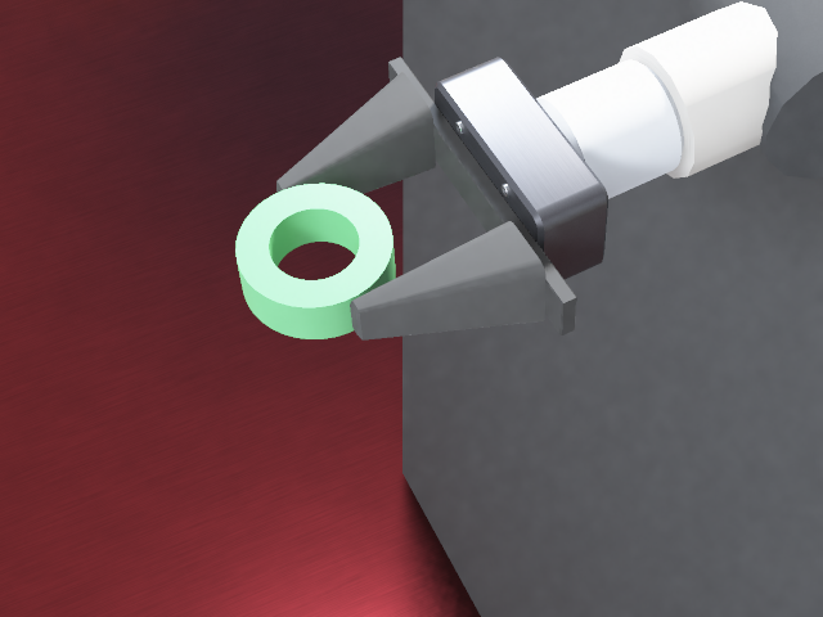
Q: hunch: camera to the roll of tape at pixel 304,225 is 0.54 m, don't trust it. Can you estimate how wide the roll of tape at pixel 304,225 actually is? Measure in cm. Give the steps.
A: Distance ≈ 60.0 cm
Edge pixels: (240, 274), (392, 248)
Apparent size = √((392 - 240)² + (274 - 248)²) = 154 px
Focal length ≈ 1720 px
Physical size = distance · apparent size / focal length = 60.0 · 154 / 1720 = 5.4 cm
